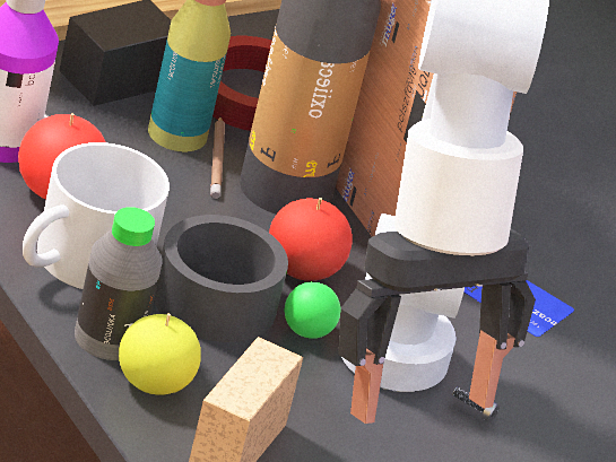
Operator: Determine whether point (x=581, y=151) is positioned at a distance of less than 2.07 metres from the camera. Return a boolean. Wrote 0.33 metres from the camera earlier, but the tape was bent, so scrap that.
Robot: False.
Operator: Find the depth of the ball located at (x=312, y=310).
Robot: 2.9 metres.
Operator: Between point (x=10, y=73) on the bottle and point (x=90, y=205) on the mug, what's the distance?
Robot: 0.12 metres.
